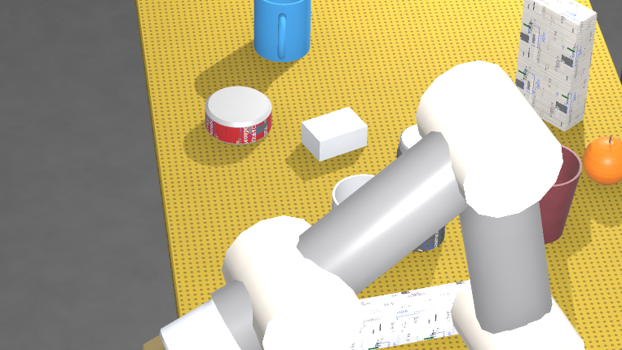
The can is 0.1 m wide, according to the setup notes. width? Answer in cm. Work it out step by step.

Real size ≈ 10.0 cm (from the question)
So the width is 10.0 cm.
